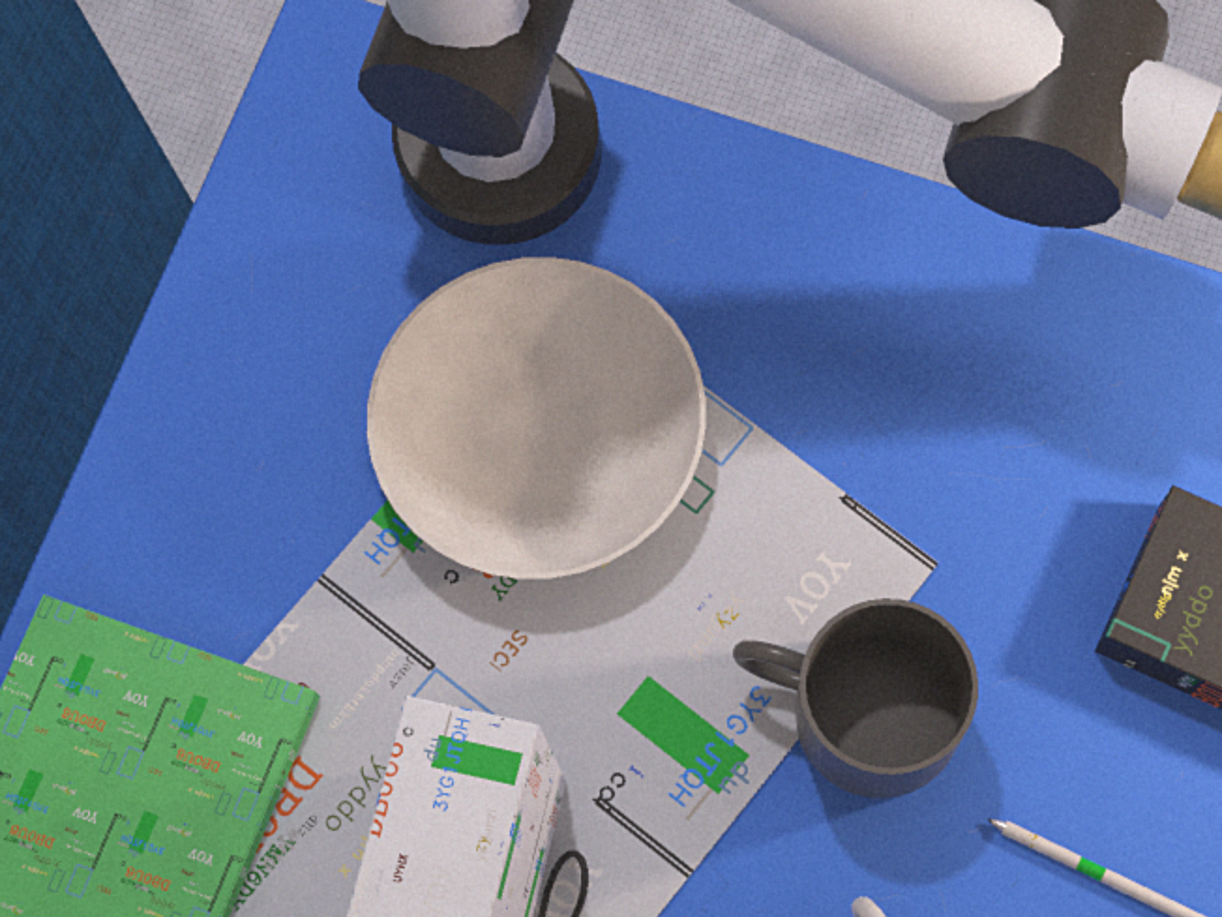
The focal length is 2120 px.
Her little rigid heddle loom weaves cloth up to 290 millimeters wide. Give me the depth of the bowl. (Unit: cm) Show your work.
True size ≈ 17.6 cm
Endpoints: (367, 431), (703, 405)
Size in pixels = √((703 − 367)² + (431 − 405)²) = 337 px
Distance = focal length × true size / size in pixels = 2120 × 17.6 / 337 = 110.7 cm
